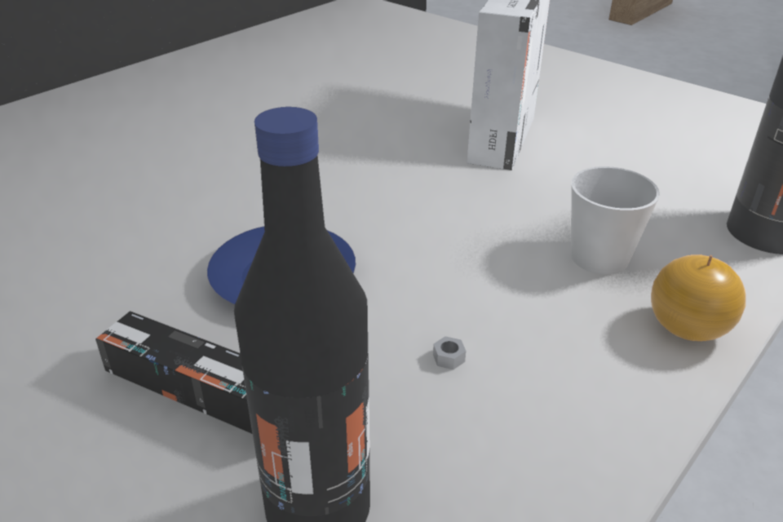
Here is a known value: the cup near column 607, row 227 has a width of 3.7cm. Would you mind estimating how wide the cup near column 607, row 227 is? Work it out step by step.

True span = 3.7 cm (as stated)
So the width is 3.7 cm.
